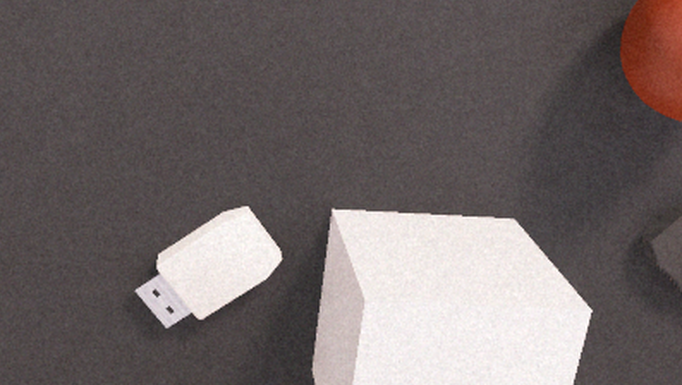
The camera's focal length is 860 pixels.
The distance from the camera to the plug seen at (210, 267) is 218 mm.
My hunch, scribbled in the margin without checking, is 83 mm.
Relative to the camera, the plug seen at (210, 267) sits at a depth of 218 mm.
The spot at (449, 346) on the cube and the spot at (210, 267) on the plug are 66 mm apart.
